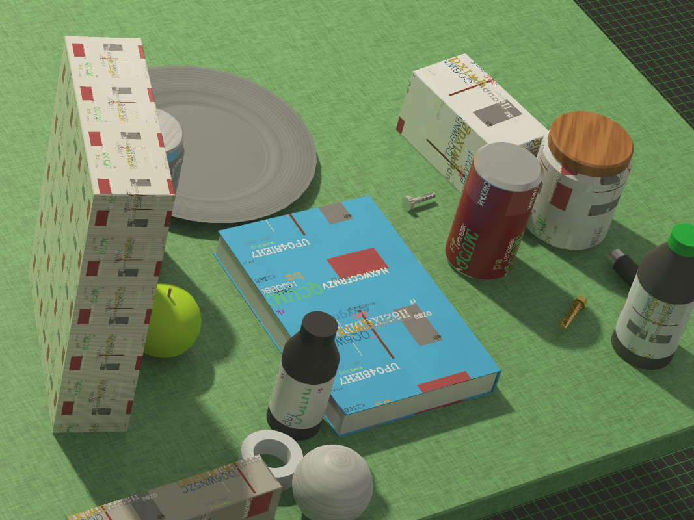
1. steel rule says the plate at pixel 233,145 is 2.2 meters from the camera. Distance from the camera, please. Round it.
2.2 meters.
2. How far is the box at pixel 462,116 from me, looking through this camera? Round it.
2.2 meters.
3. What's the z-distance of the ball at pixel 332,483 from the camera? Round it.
1.8 meters.
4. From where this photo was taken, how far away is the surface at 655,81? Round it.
3.9 meters.
